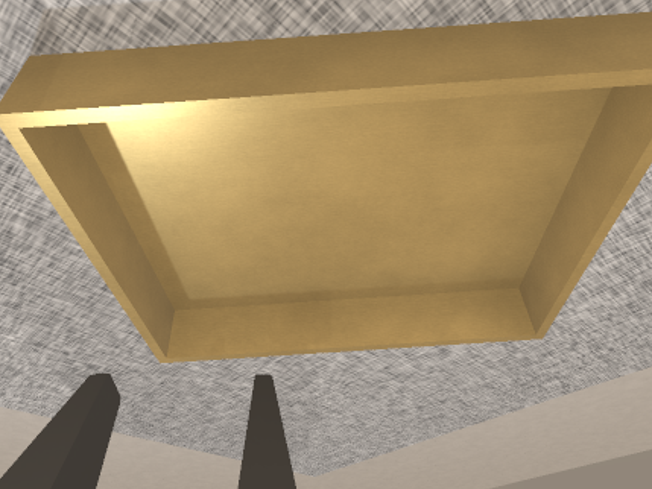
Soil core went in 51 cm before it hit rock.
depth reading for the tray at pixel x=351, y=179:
24 cm.
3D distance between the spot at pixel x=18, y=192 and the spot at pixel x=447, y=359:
32 cm.
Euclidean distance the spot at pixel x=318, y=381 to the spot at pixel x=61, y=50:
32 cm.
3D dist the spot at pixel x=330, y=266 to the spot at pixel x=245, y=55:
14 cm.
